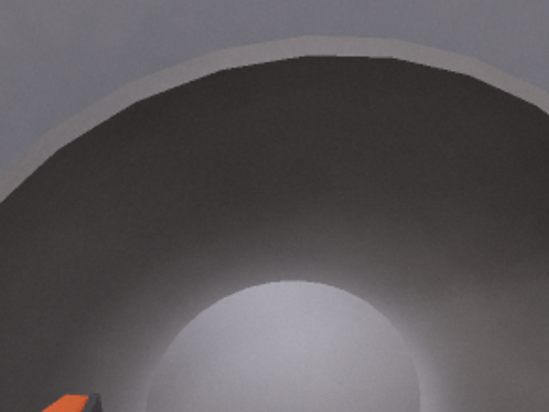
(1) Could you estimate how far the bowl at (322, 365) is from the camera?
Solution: approximately 175 mm
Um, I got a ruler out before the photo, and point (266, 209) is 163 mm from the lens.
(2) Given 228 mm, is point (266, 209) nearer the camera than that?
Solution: yes
